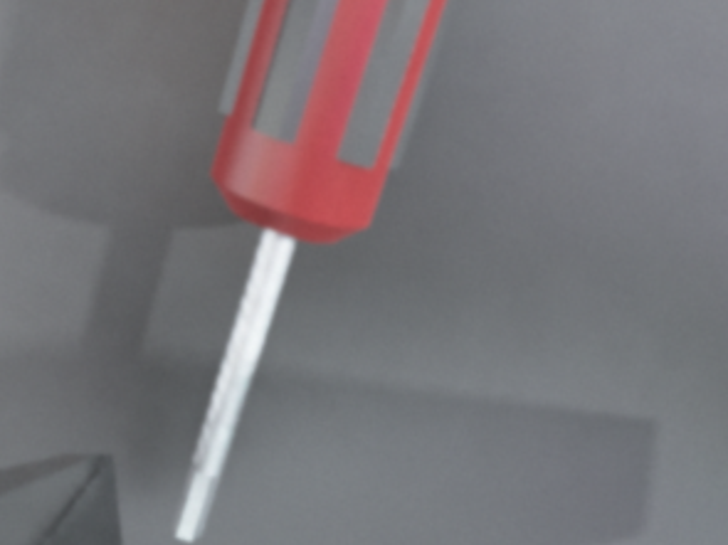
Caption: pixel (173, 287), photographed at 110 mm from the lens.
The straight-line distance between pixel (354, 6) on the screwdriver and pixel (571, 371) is 56 mm.
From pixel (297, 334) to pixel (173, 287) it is 17 mm.
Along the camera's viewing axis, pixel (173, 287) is 110 mm out.
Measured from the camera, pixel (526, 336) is 111 mm away.
